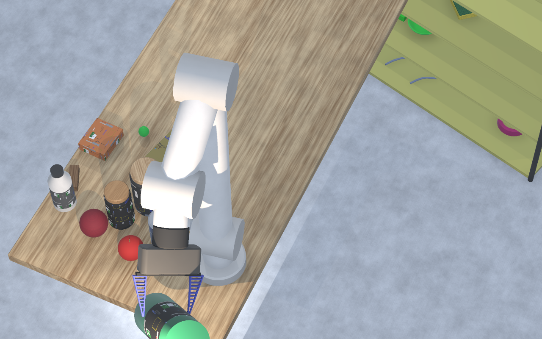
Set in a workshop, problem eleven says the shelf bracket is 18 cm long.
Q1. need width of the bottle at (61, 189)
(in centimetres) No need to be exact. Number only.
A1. 5

